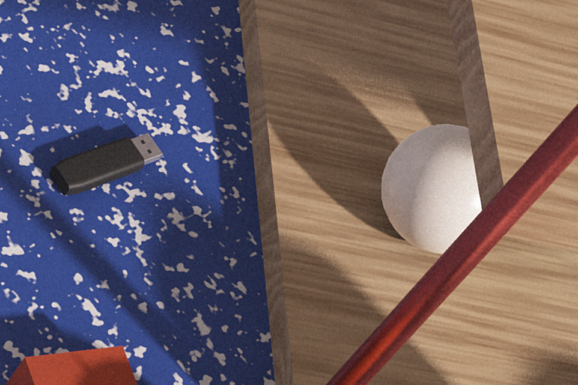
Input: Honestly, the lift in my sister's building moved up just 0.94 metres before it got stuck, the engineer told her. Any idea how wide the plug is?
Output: 0.016 metres
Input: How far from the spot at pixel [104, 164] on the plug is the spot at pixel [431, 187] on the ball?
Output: 0.14 metres
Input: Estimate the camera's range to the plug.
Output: 1.021 metres
